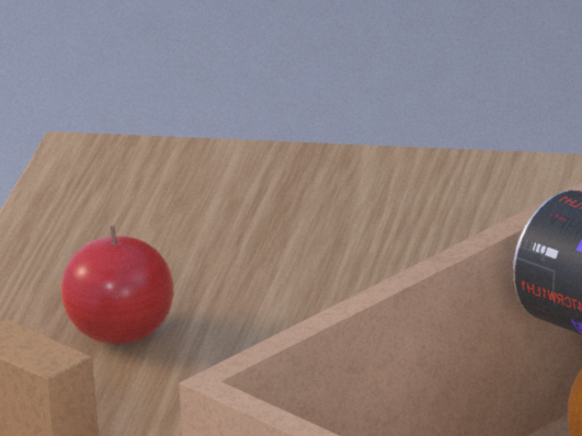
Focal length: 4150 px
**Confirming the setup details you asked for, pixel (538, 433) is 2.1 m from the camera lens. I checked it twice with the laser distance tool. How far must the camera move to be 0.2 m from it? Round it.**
1.9 m.

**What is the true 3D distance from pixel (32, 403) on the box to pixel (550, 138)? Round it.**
1.9 m.

